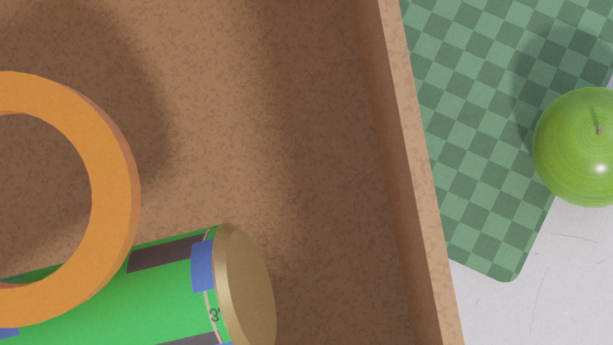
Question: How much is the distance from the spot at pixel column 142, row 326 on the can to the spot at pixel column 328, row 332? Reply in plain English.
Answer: It's about 17.5 cm.

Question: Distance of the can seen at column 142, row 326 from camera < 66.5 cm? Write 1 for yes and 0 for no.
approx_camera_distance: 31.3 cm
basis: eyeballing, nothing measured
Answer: 0

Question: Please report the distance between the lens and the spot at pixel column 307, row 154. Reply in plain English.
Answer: Approximately 119.7 cm.

